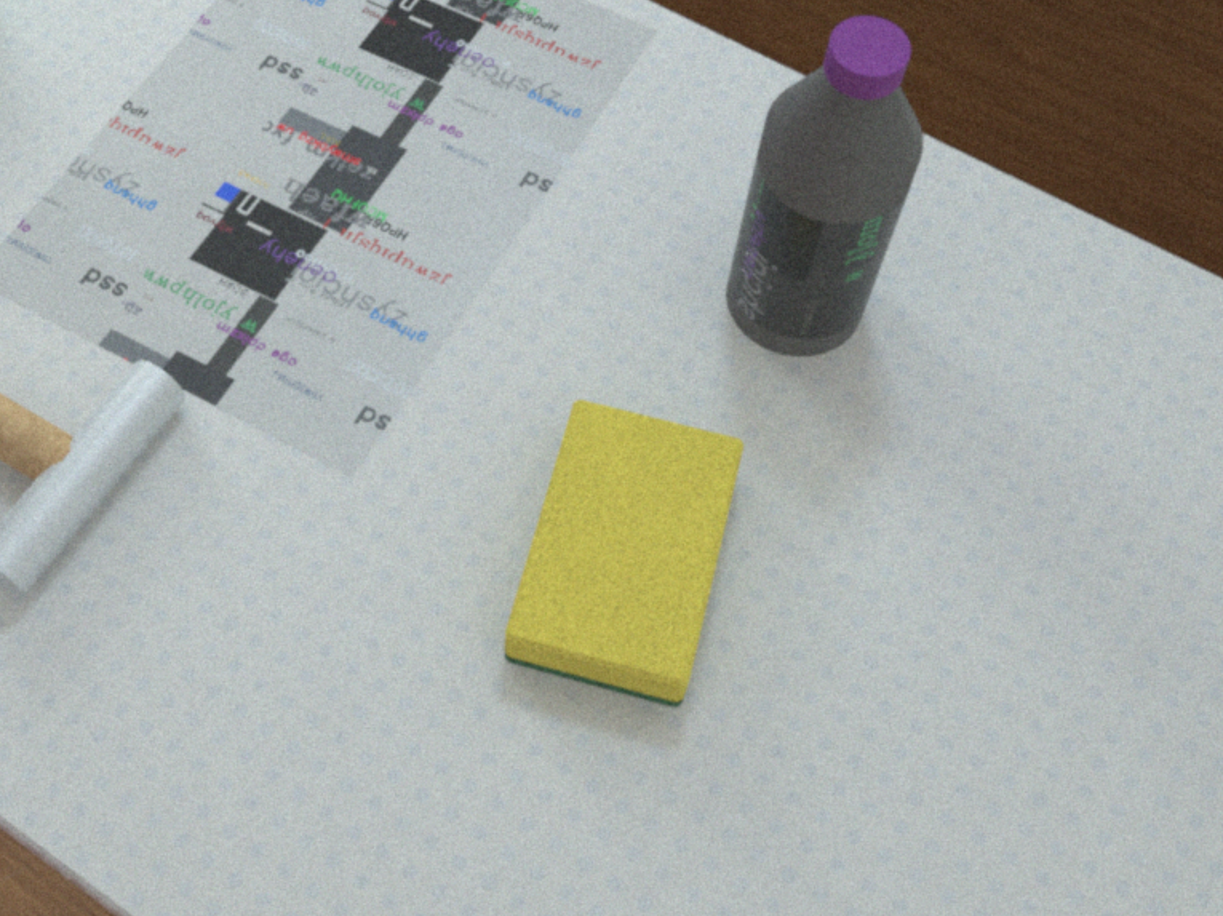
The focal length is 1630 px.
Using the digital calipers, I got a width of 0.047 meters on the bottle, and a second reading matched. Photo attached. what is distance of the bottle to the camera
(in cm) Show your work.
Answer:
Real size ~ 4.7 cm (from the question)
Opposite edges: (755, 167), (902, 204)
Apparent size = sqrt((902 - 755)**2 + (204 - 167)**2) = 152 px
Depth = focal length * real size / apparent size = 1630 * 4.7 / 152 = 50.4 cm
